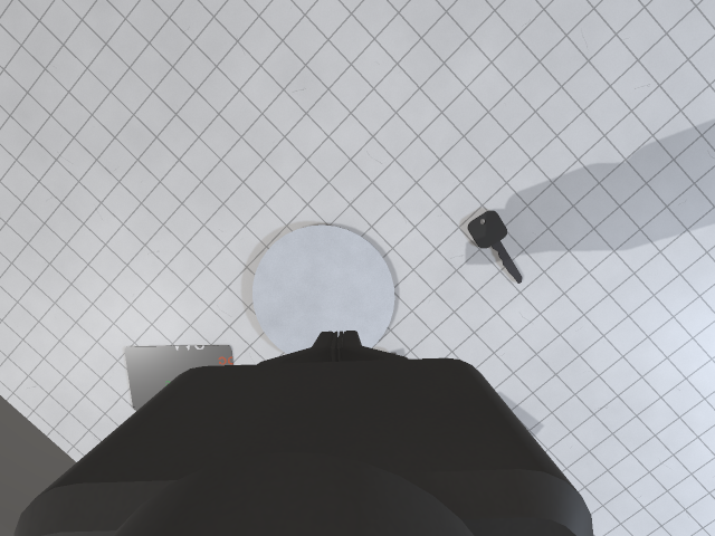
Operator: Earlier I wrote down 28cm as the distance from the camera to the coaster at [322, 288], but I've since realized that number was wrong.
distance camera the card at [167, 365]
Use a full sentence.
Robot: The depth of the card at [167, 365] is 24.9cm.
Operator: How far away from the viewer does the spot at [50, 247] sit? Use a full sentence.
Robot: Measured from the camera, the spot at [50, 247] is 24.1cm away.
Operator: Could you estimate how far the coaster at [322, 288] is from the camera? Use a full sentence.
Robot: The range from the camera to the coaster at [322, 288] is 23.1cm.
